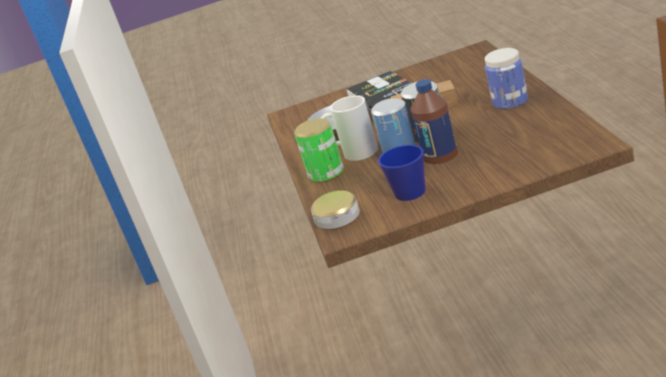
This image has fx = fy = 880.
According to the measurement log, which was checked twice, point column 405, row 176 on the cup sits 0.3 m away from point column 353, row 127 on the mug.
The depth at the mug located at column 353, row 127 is 2.24 m.
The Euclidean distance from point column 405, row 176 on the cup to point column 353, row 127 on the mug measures 0.3 m.
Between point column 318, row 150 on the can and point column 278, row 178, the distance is 2.13 m.
